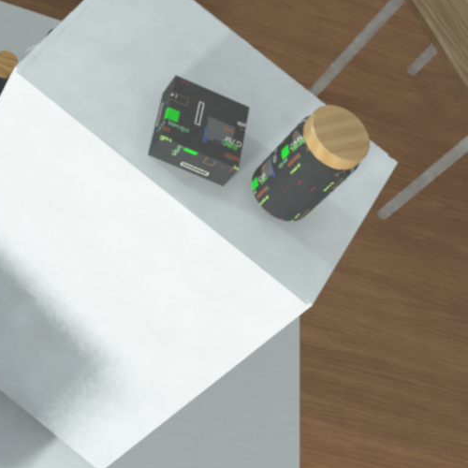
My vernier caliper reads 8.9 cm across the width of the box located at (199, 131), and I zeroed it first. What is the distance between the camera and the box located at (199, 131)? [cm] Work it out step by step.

Physical span ≈ 8.9 cm (your figure)
Endpoints: (158, 113), (242, 148)
Span in the image = √((242 − 158)² + (148 − 113)²) = 91 px
Focal length ≈ 1110 px
Depth = focal length × physical span / span in the image = 1110 × 8.9 / 91 = 108.6 cm
